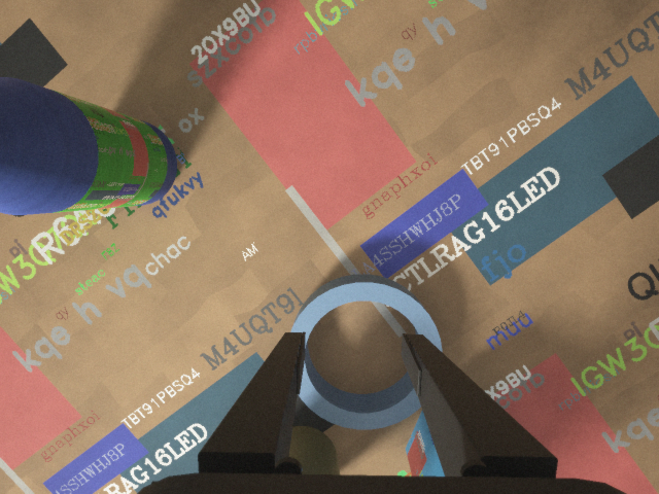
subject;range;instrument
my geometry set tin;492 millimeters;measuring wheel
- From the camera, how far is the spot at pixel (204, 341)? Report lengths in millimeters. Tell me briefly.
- Close to 277 millimeters.
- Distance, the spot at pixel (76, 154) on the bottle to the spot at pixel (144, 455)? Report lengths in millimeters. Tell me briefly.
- Around 236 millimeters, point to point.
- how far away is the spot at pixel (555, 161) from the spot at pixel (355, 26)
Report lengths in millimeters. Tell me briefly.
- Straight line: 153 millimeters.
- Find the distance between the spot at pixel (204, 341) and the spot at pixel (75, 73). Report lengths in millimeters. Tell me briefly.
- Around 196 millimeters, point to point.
